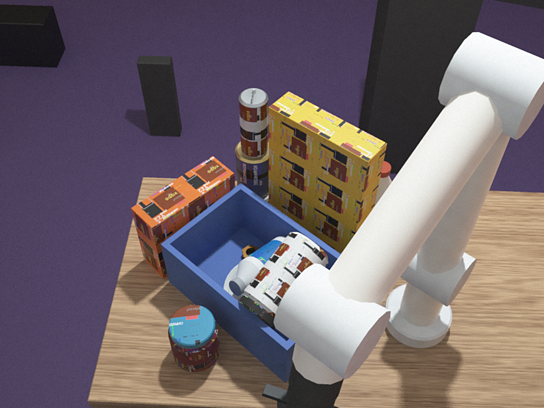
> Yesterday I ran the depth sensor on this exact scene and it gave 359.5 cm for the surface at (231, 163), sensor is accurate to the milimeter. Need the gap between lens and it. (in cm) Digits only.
359.5
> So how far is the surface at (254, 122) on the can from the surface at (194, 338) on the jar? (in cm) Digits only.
55.4
